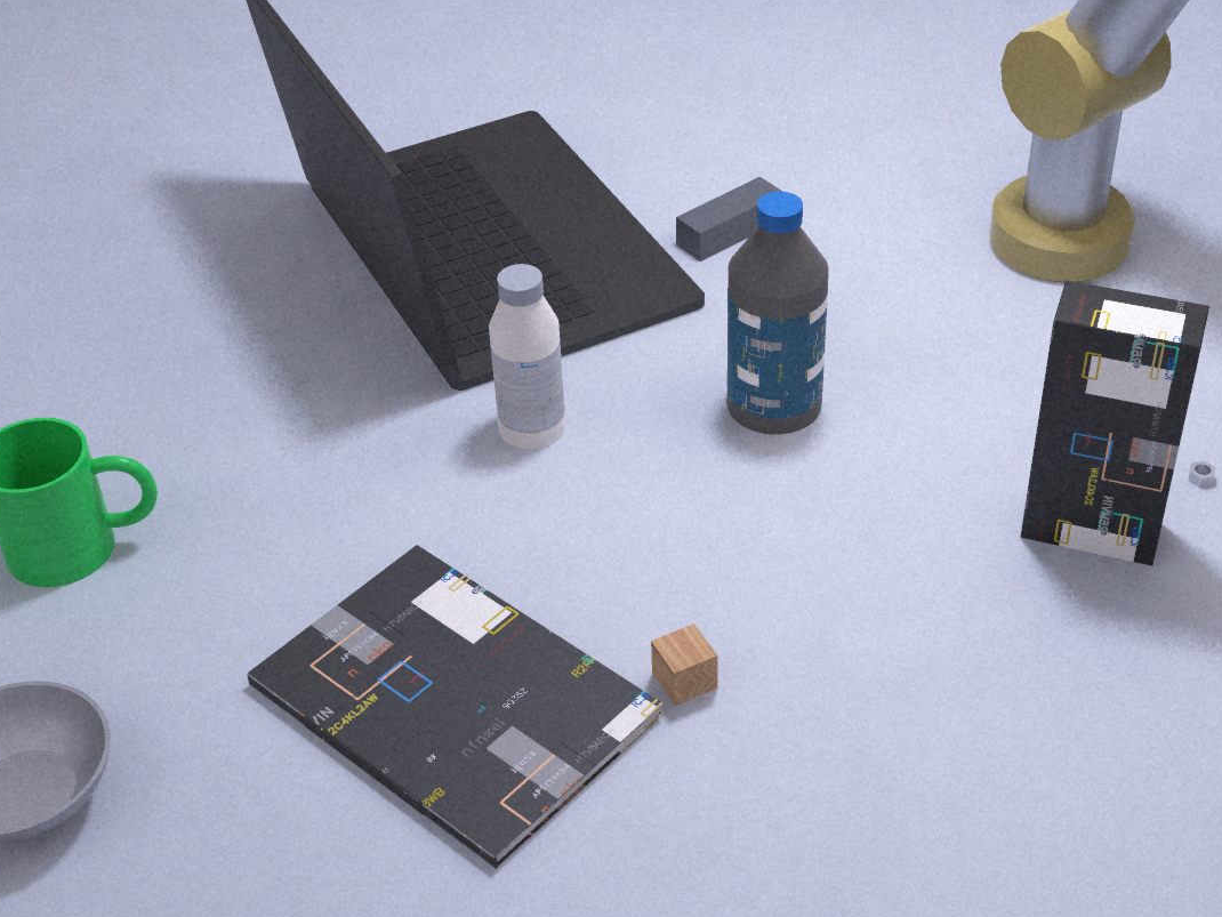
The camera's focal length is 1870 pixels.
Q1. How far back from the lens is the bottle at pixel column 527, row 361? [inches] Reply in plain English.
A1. The distance between the lens and the bottle at pixel column 527, row 361 is 49.8 in.

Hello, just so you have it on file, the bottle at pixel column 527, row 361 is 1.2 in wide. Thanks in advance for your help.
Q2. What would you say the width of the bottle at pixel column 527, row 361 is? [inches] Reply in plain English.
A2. The true width of the bottle at pixel column 527, row 361 is 1.2 in.

